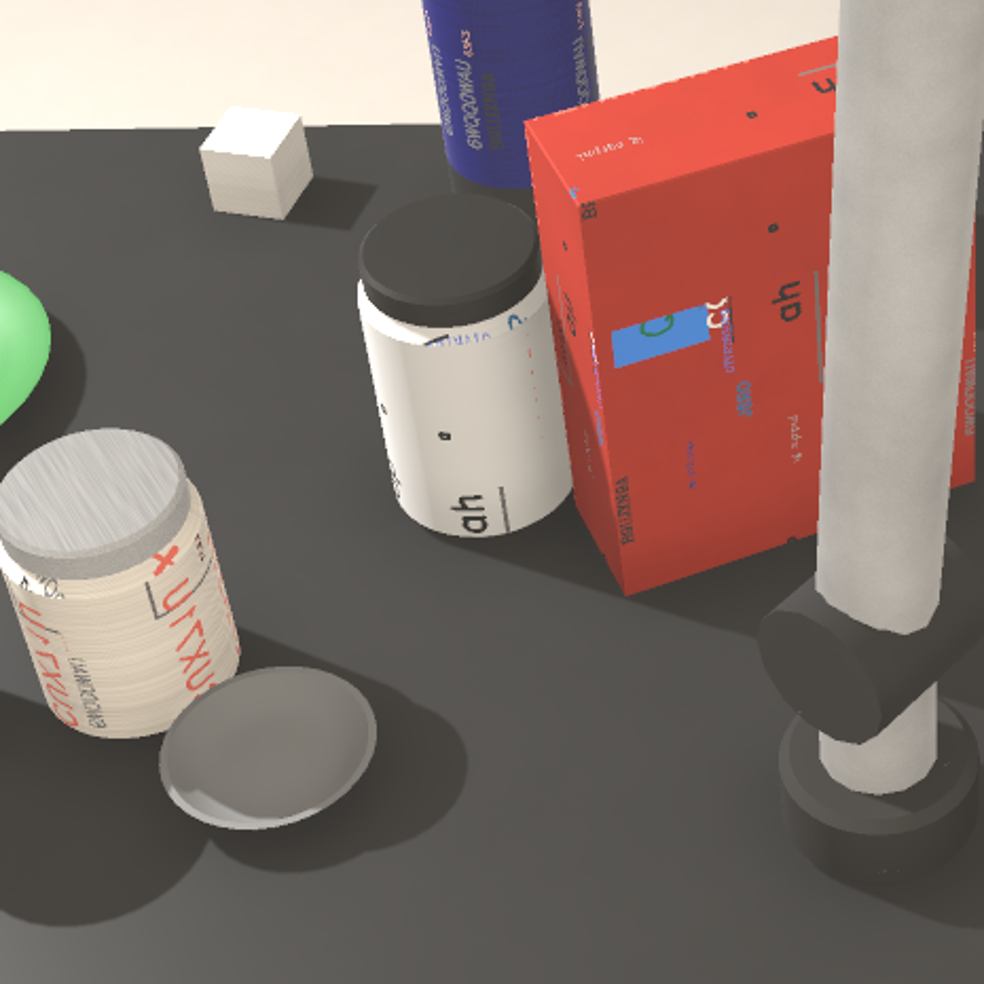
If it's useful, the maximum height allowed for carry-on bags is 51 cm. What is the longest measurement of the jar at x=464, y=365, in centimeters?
14.3 cm
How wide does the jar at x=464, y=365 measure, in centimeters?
7.4 cm
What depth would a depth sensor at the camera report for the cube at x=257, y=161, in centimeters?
124.2 cm
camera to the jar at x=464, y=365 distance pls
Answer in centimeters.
101.7 cm
